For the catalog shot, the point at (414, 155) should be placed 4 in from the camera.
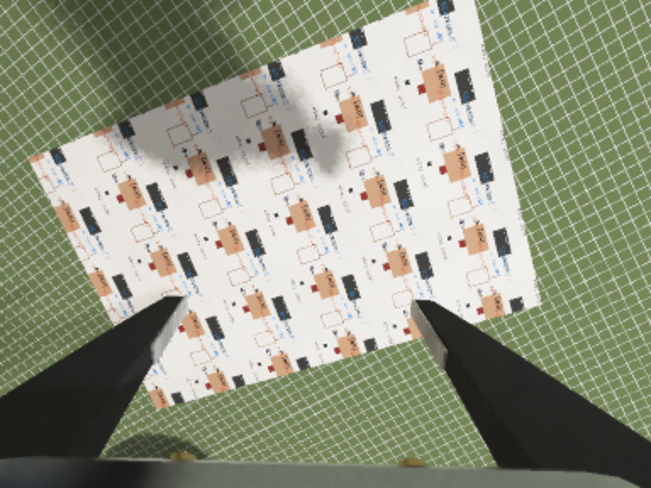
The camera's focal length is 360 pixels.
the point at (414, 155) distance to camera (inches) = 9
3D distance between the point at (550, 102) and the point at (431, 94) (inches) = 3
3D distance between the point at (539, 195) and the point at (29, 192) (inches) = 13
